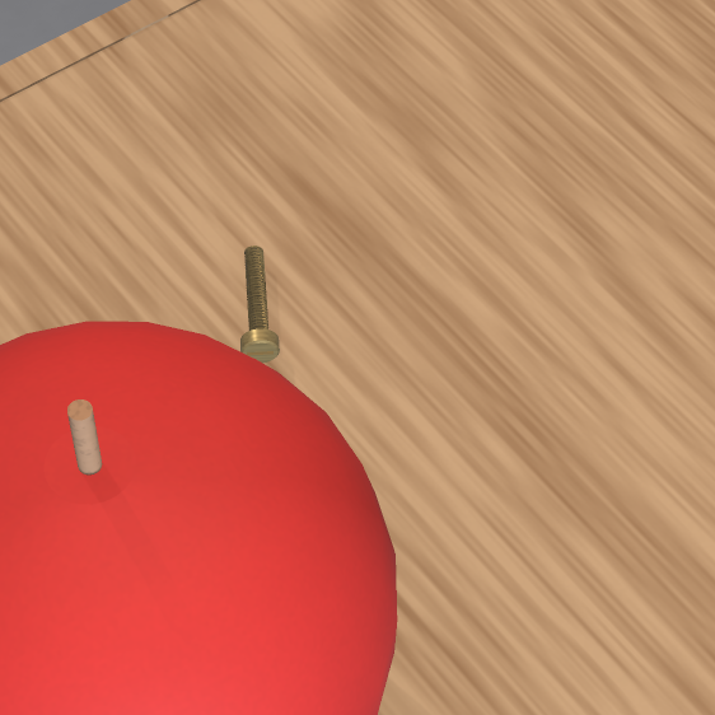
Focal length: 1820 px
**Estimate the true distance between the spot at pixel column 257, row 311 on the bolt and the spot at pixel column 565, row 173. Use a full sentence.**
The distance from the spot at pixel column 257, row 311 on the bolt to the spot at pixel column 565, row 173 is 5.8 cm.

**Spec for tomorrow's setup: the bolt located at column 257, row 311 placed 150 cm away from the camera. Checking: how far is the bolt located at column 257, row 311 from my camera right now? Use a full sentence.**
The z-distance from the camera to the bolt located at column 257, row 311 is 26.9 cm.

